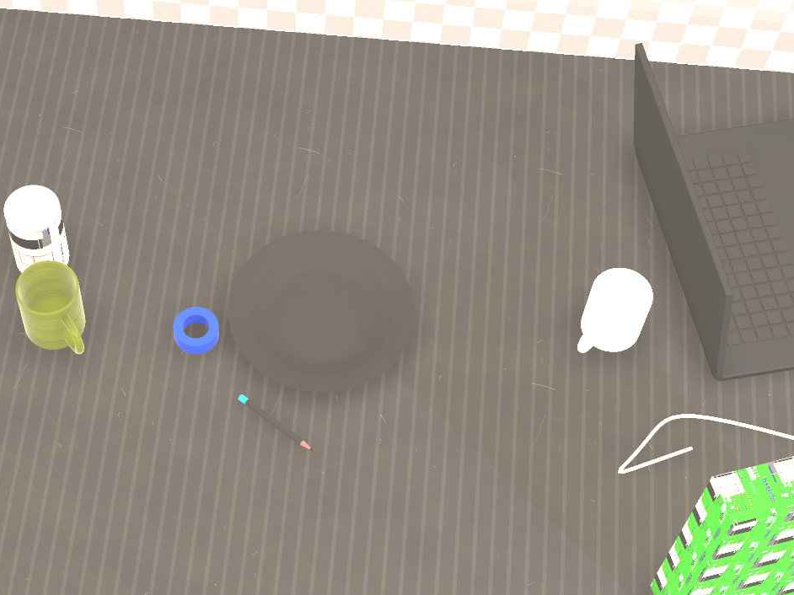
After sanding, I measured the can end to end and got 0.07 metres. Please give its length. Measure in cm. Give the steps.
Physical size = 7.0 cm (given)
Answer: 7.0 cm
